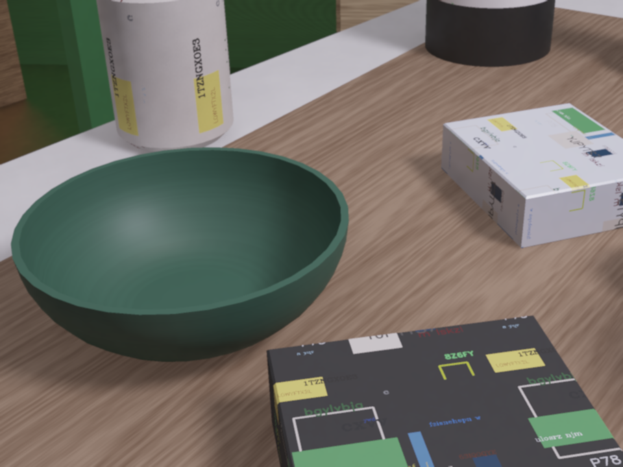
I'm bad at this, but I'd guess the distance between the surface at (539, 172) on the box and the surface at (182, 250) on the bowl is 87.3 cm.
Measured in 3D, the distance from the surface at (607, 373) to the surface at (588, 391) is 1.4 cm.
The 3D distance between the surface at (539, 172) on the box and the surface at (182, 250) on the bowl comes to 16.5 cm.
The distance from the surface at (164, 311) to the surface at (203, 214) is 11.6 cm.
